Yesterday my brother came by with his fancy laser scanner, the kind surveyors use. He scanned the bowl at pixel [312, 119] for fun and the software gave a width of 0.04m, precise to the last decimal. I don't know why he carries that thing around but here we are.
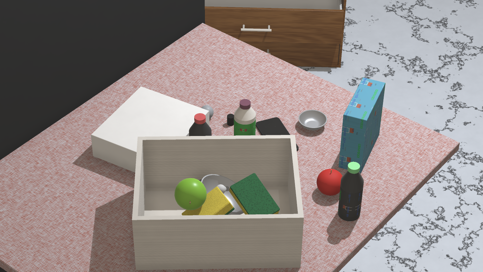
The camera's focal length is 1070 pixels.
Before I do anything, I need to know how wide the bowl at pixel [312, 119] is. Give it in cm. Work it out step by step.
Real size ≈ 4.0 cm (your figure)
No estimate is needed, so the answer is 4.0 cm.
